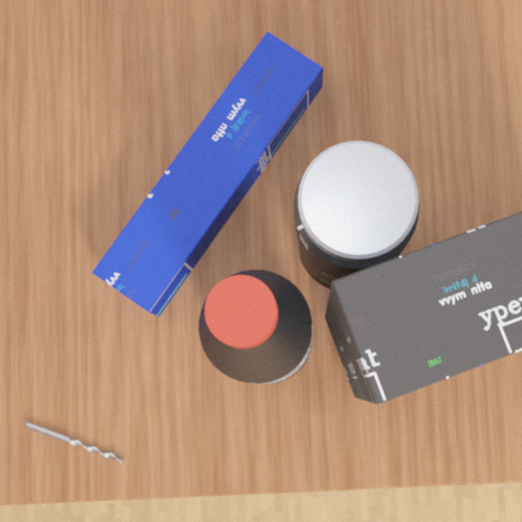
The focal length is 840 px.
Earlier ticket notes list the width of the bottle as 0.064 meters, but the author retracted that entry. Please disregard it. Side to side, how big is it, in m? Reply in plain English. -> The physical width of the bottle comes out to 0.058 meters.
